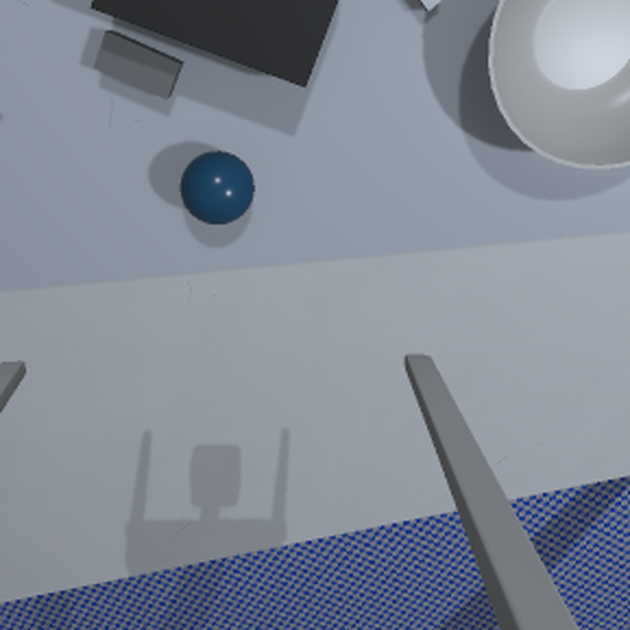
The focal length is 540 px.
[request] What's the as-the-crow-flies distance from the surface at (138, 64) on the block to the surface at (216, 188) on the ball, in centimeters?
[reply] 10.7 cm
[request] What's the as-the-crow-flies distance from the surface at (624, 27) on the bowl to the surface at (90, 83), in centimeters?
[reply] 40.4 cm
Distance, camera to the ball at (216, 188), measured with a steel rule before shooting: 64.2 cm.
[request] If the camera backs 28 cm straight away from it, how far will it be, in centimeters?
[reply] 92.2 cm
